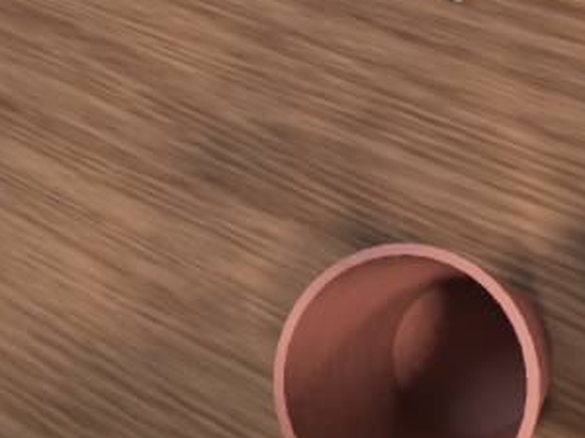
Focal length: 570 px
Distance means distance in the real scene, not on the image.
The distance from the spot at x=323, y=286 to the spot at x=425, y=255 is 3 centimeters.
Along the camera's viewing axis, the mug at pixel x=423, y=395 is 23.6 centimeters out.
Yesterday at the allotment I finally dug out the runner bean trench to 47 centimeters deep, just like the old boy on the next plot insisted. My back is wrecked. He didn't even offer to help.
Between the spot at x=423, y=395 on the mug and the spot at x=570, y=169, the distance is 11.8 centimeters.
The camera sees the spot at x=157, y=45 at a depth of 34.1 centimeters.
